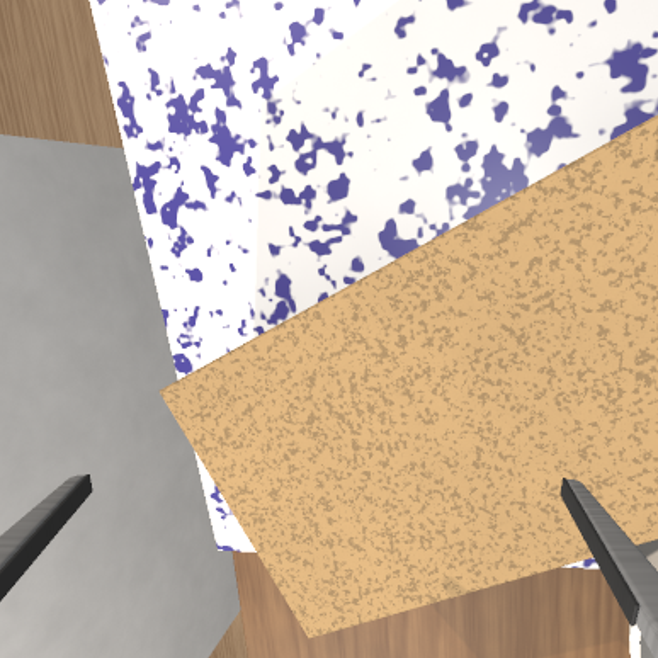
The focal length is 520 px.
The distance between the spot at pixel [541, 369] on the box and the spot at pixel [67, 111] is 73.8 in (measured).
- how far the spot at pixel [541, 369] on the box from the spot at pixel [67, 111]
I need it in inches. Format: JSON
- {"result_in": 73.8}
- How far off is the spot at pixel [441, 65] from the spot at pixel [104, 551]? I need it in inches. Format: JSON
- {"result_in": 36.2}
